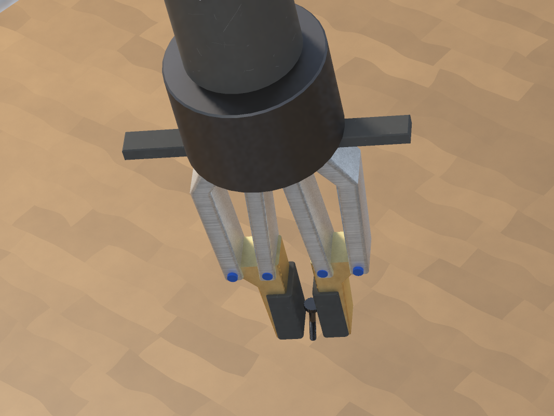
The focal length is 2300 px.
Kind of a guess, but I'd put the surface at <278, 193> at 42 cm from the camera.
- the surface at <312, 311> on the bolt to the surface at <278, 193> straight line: 122.4 cm
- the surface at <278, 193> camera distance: 221.4 cm
